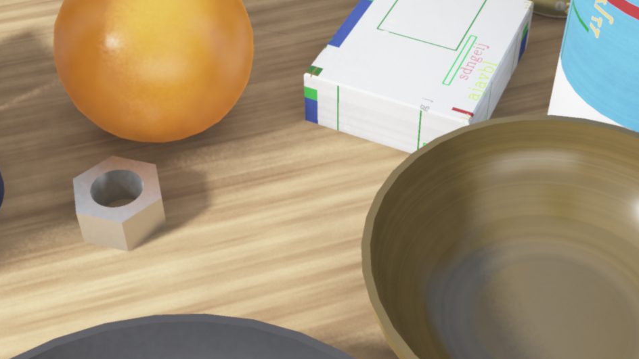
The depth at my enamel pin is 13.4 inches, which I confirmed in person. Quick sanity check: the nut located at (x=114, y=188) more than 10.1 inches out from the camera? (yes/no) Yes.
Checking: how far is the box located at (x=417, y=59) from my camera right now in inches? Around 16.5 inches.
